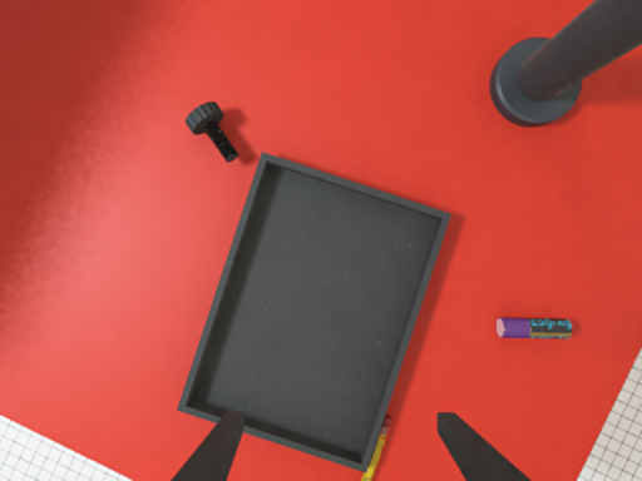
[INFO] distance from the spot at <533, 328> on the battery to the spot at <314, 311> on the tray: 22.7 centimetres
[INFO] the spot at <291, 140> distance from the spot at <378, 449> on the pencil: 34 centimetres
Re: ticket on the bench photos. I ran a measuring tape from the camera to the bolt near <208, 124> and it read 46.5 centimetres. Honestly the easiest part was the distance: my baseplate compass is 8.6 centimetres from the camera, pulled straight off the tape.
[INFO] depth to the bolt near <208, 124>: 46.5 centimetres
